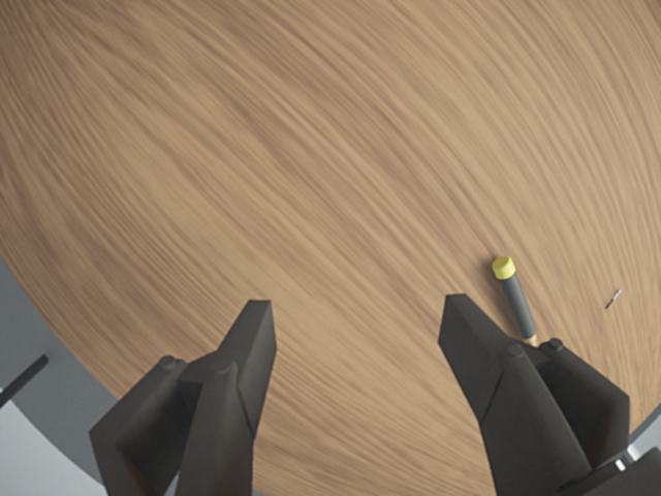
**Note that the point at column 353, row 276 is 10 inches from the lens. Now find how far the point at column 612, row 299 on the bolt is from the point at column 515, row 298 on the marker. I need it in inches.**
7.5 inches

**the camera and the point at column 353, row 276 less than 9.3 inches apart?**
no

